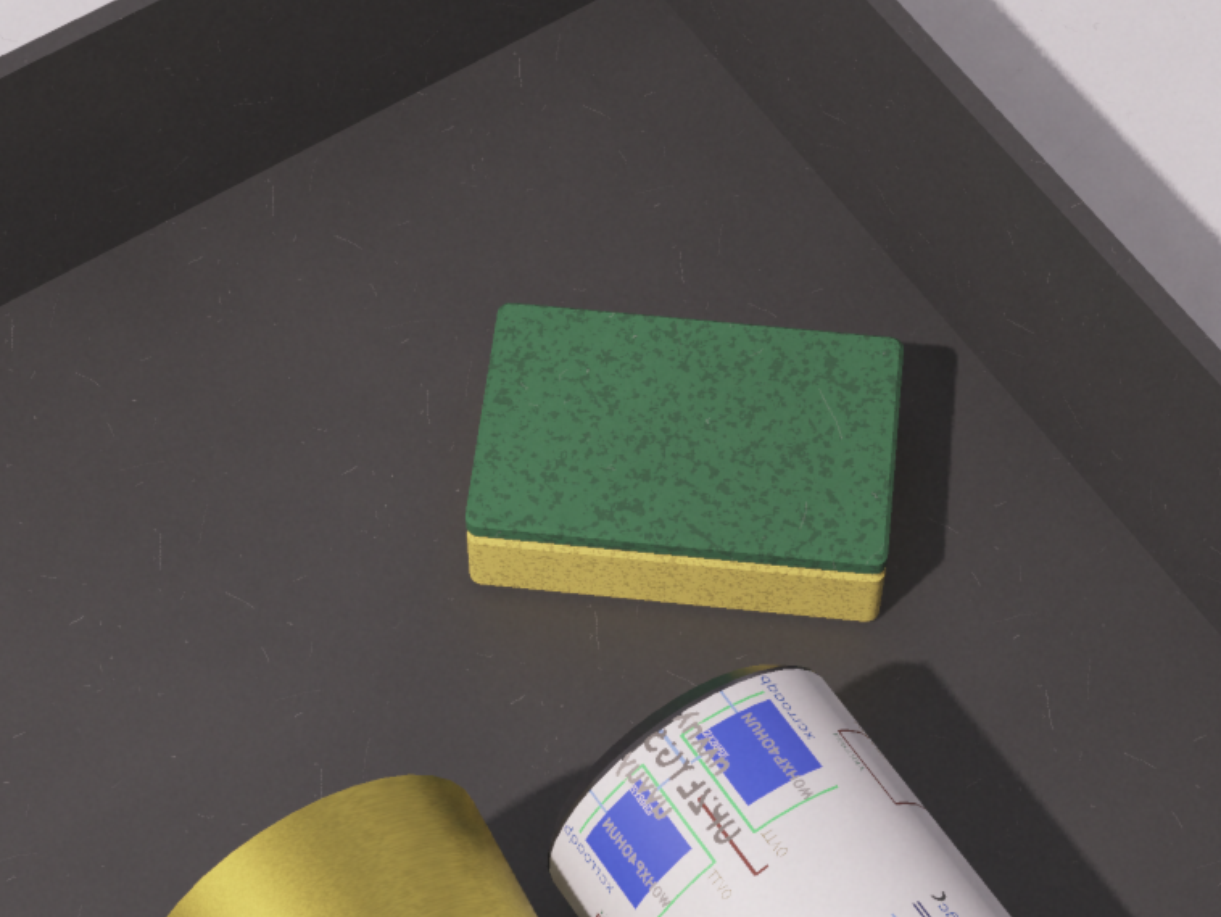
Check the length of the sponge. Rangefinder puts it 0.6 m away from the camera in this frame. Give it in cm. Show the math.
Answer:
Distance = 60.0 cm (from the question)
Edge pixels: (477, 441), (892, 480)
Size in pixels = sqrt((892 - 477)^2 + (480 - 441)^2) = 417 px
Focal length: about 3030 px
Physical size = distance * size in pixels / focal length = 60.0 * 417 / 3030 = 8.3 cm
